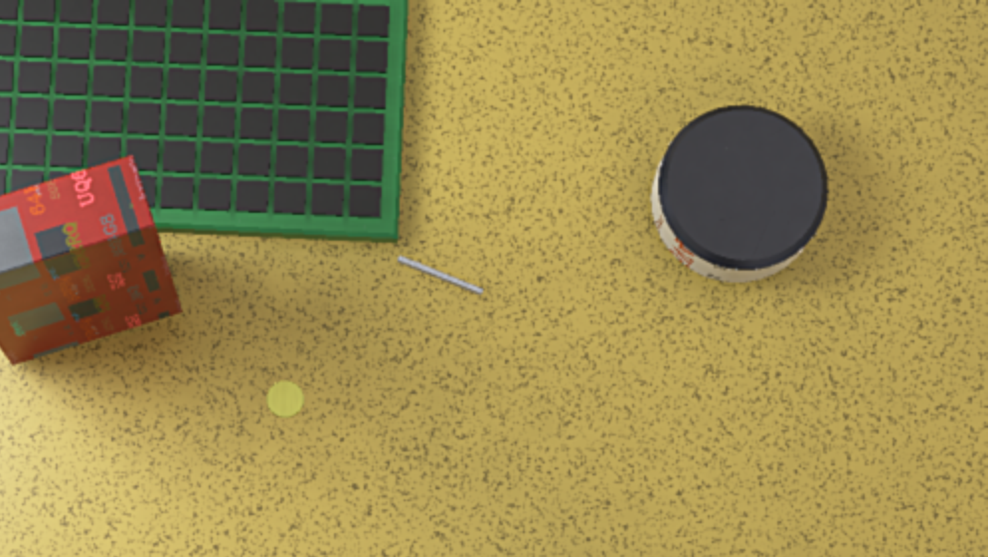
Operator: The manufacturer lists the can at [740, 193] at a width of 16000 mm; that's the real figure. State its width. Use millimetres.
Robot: About 85 mm, going by the photo. Is 16000 mm a typo?
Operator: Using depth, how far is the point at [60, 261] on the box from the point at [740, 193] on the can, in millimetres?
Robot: 351 mm
